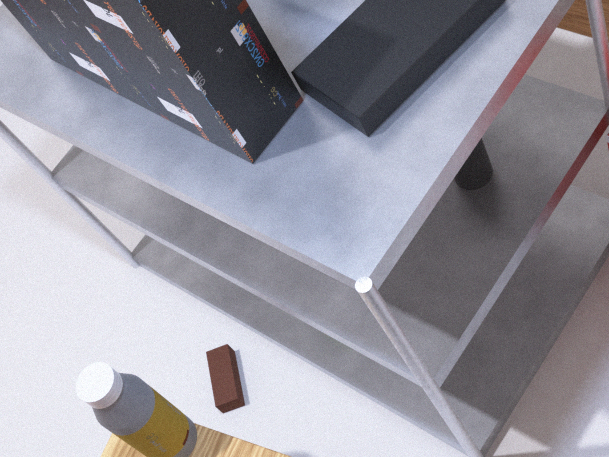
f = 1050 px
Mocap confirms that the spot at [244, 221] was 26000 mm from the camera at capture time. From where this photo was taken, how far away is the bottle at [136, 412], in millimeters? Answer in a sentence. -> That's 752 mm.
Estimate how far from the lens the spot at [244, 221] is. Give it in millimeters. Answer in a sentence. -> About 655 mm, going by the photo. Is 26000 mm a typo?
